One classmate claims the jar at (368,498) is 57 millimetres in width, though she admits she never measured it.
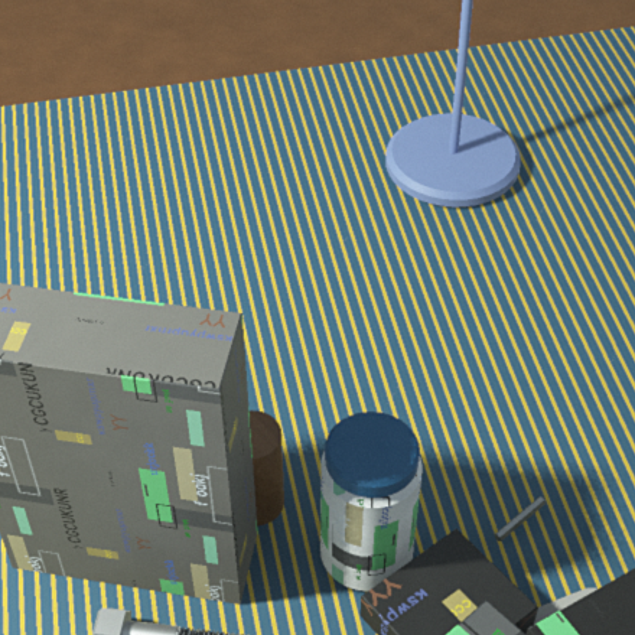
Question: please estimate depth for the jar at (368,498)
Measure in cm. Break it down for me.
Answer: Actual span ≈ 6.0 cm
Edges: (321, 501), (417, 501)
Span in the image = 417 - 321 = 96 px
Focal length ≈ 1190 px
Depth = focal length × actual span / span in the image = 1190 × 6.0 / 96 = 74.4 cm
